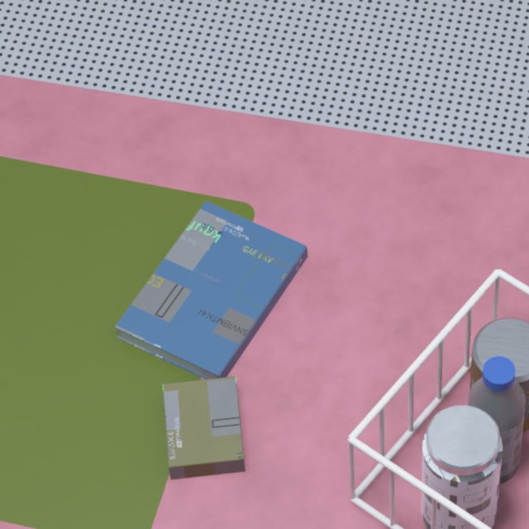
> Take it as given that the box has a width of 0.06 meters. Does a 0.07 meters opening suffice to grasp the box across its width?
Yes.
